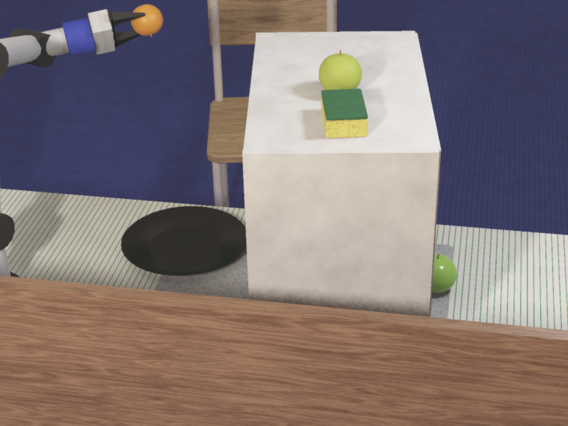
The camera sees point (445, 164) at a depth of 14 feet.
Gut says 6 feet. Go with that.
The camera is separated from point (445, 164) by 14 feet.
